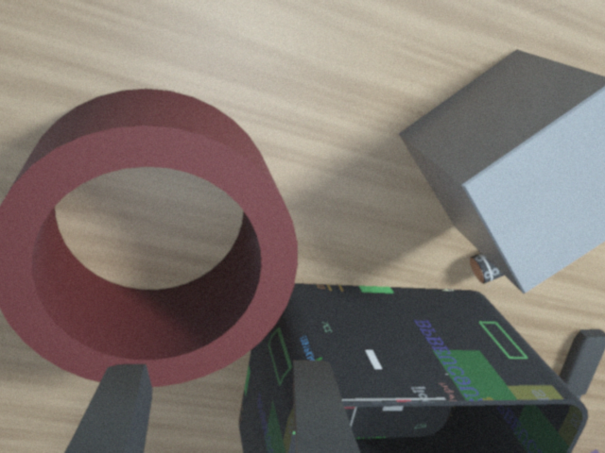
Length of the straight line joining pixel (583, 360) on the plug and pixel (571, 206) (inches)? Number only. 6
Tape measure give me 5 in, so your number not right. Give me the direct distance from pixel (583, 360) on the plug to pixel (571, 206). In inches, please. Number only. 5
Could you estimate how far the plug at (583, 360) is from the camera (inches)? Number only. 11
